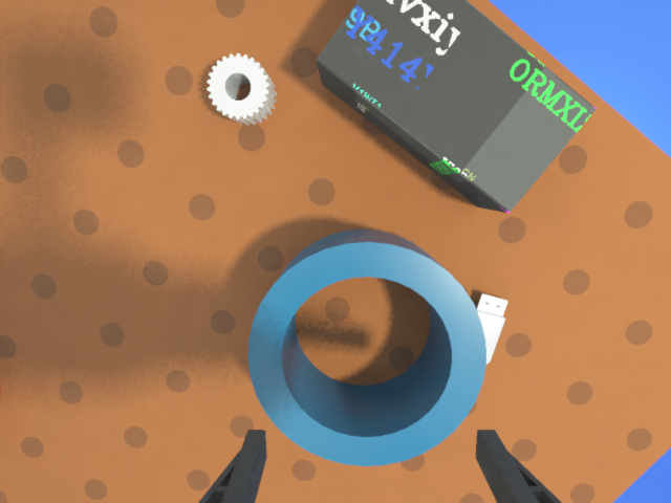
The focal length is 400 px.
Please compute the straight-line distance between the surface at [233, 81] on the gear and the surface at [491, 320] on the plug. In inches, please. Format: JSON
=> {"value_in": 7}
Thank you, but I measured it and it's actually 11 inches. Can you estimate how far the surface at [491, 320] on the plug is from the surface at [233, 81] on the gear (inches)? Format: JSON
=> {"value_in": 11}
